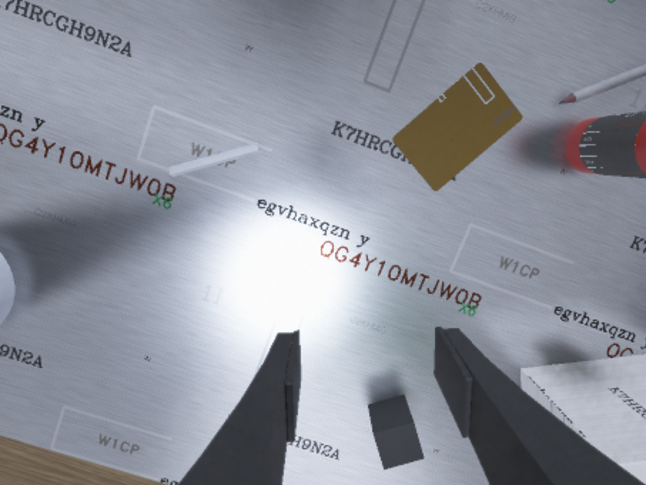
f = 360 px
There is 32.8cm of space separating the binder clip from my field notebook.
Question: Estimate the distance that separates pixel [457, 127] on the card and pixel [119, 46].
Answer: 25.2cm.

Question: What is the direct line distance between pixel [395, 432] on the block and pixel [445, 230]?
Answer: 15.7cm.

